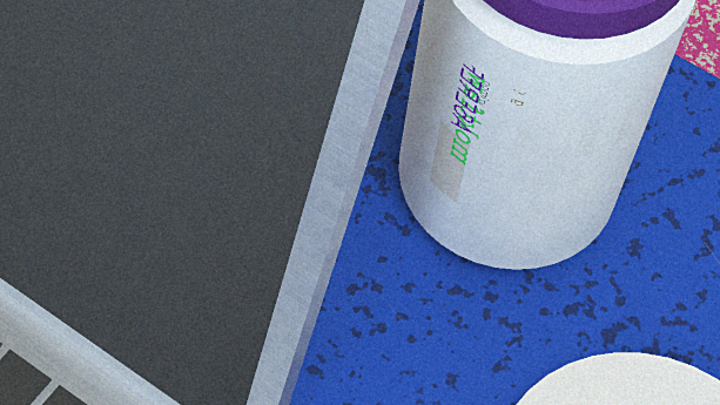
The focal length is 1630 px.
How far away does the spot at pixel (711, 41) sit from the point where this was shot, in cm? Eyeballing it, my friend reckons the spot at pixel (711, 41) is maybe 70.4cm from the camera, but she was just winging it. ~160.8cm
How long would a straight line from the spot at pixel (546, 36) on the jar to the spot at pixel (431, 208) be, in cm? ~10.4cm
